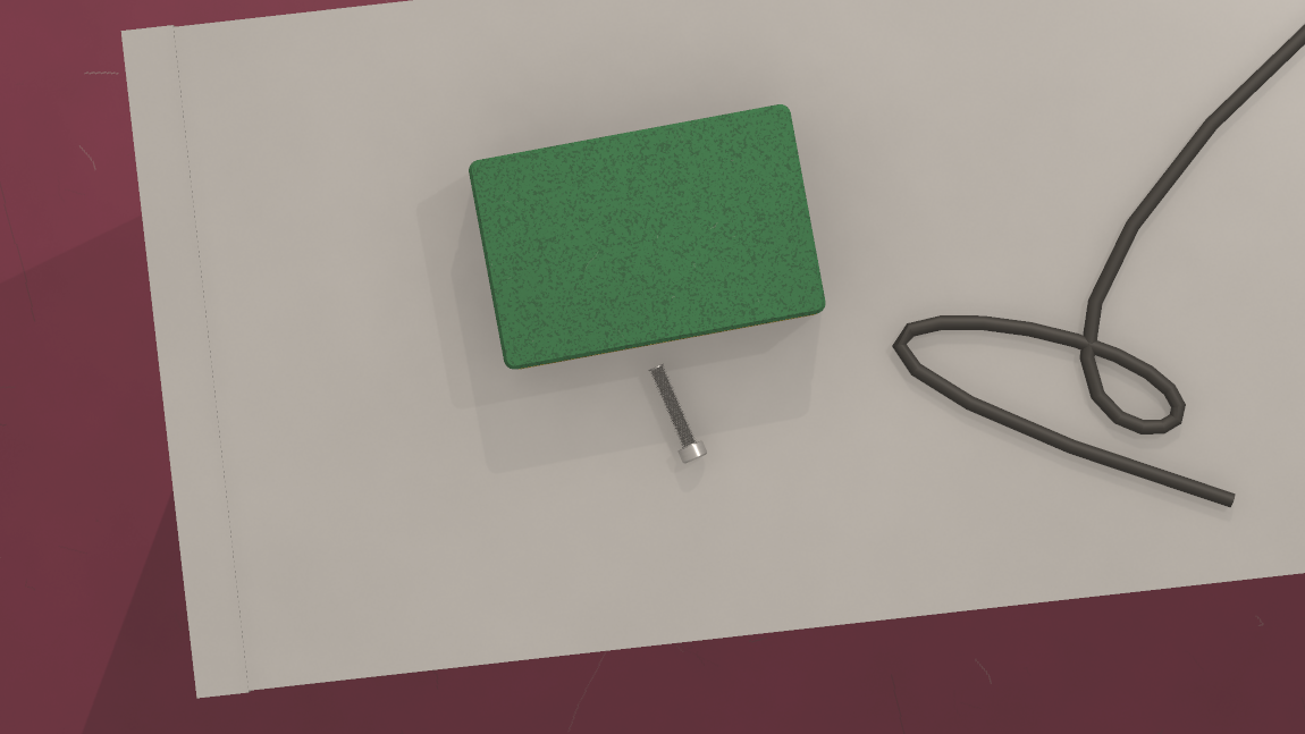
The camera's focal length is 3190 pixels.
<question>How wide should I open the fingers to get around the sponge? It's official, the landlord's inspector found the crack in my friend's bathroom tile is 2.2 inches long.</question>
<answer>2.4 inches.</answer>
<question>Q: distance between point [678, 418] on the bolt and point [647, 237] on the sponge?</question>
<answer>2.2 inches.</answer>
